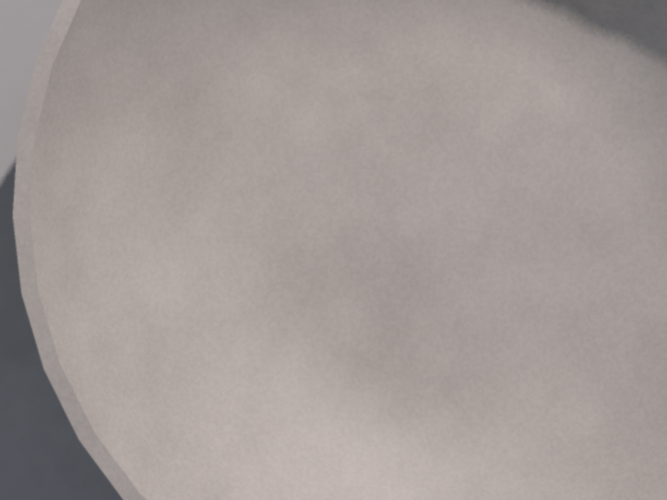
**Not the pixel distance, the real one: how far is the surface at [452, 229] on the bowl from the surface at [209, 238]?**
4.8cm.

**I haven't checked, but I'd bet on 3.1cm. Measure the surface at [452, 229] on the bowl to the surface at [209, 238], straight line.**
4.8cm.

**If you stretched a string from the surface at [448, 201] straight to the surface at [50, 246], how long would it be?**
8.1cm.

